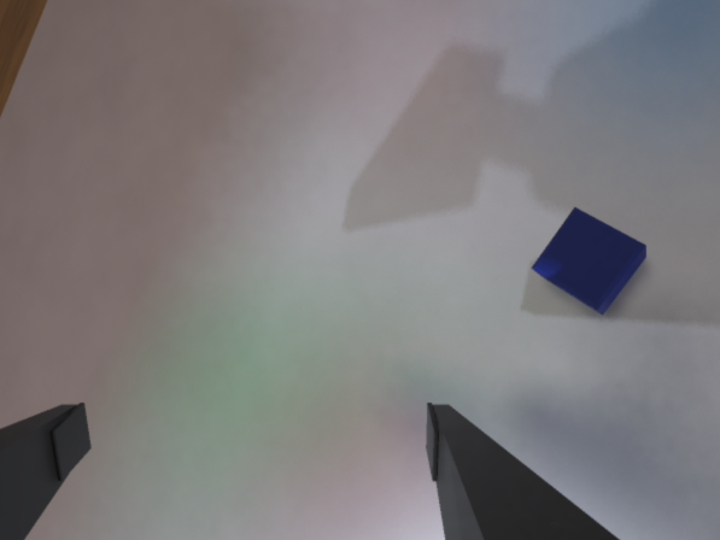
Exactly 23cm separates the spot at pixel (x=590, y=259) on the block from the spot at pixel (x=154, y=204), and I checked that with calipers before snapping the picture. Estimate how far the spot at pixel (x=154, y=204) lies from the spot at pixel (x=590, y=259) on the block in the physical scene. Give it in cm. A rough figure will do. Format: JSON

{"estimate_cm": 23}

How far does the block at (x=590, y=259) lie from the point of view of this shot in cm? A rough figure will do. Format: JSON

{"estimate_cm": 15}

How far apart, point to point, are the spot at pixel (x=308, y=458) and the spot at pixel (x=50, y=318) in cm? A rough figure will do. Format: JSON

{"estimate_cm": 21}

